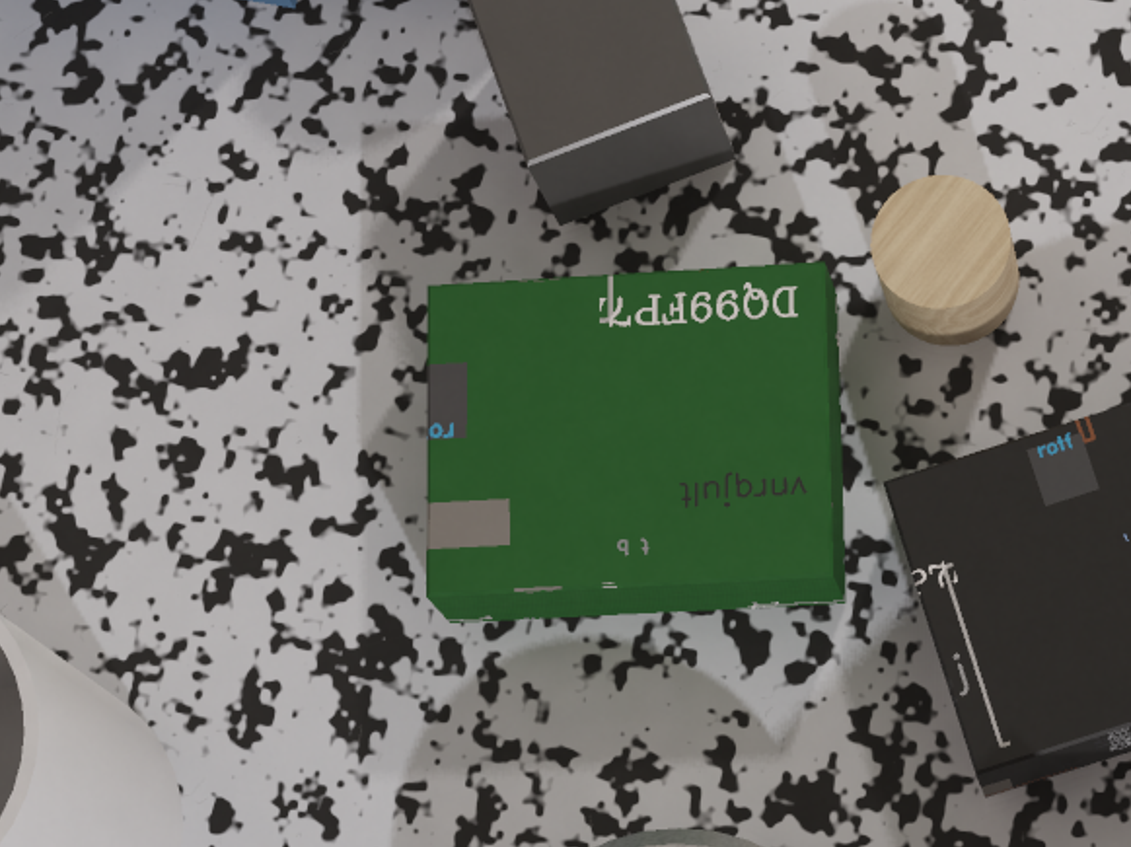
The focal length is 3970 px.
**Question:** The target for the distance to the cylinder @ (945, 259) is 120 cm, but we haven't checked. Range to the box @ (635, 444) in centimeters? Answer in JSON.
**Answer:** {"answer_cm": 86.4}

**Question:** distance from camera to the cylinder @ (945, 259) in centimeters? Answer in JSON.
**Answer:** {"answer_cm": 86.5}

